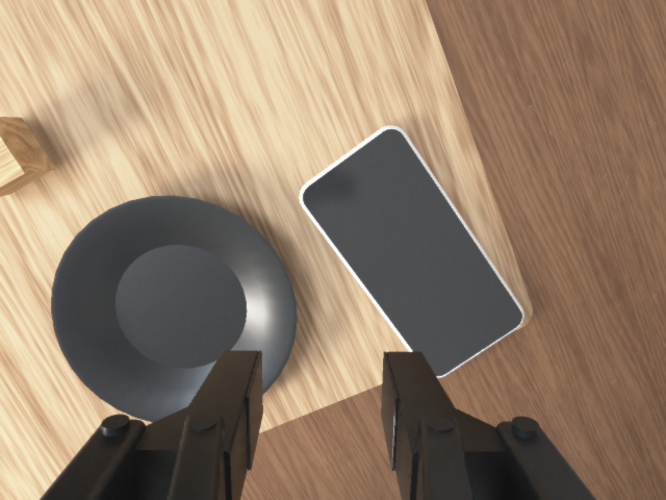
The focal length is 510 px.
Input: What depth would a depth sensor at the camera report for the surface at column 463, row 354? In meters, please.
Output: 0.342 m
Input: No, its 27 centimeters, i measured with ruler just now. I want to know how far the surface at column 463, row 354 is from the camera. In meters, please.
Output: 0.27 m
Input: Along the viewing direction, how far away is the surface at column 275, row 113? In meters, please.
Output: 0.245 m
